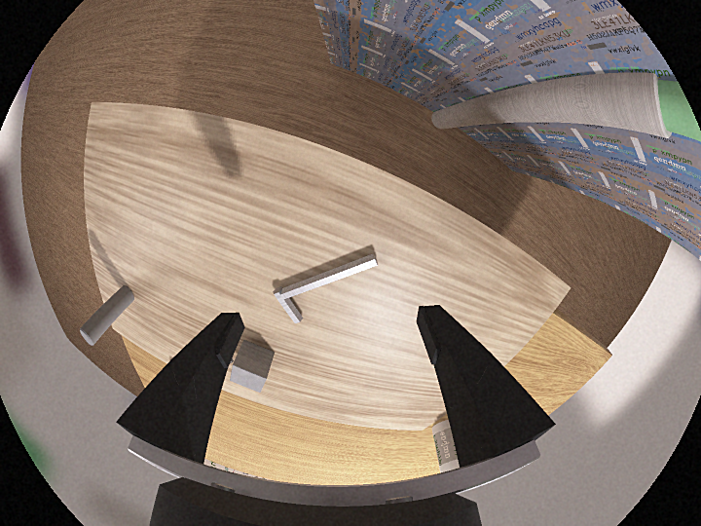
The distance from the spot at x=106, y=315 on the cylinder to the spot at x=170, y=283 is 86 mm.
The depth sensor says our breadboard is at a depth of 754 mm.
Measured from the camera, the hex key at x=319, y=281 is 150 mm away.
